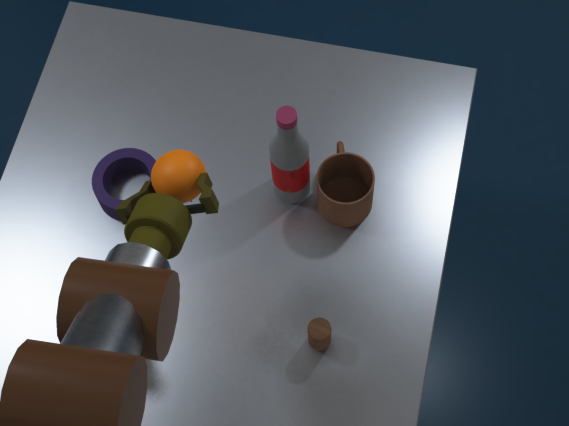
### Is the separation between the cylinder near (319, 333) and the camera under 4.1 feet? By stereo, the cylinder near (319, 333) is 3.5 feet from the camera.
yep

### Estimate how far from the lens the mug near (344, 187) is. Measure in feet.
3.9 feet

